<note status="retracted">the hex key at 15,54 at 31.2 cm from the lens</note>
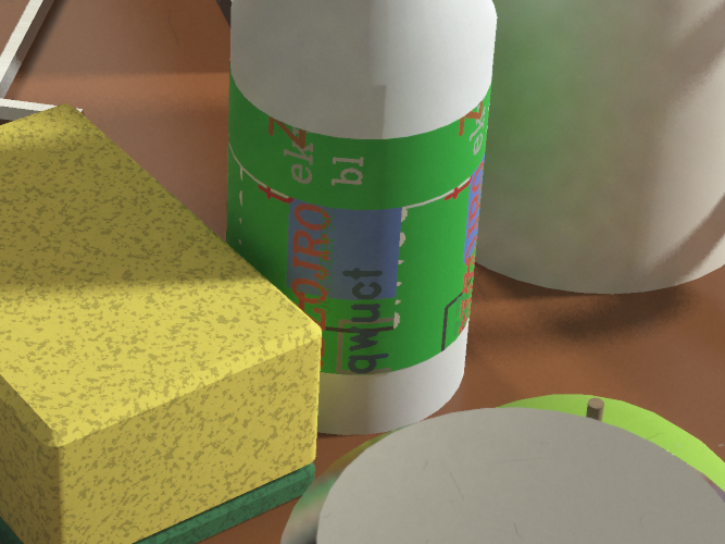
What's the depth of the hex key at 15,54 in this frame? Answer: 57.1 cm or so.
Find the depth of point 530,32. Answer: The depth is 48.4 cm.
